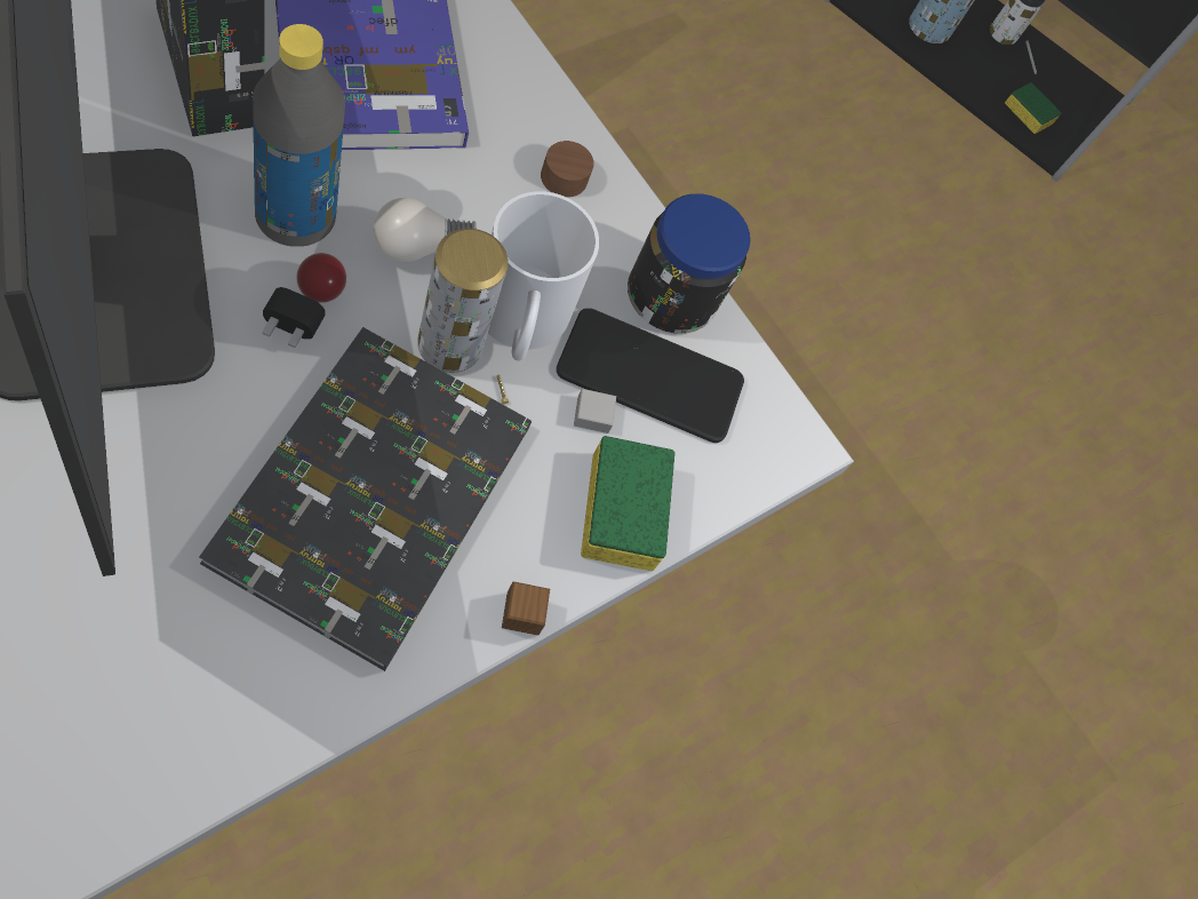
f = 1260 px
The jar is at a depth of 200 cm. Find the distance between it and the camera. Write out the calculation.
Depth = 200.0 cm (given)
There's nothing to calculate: the depth is 200.0 cm.
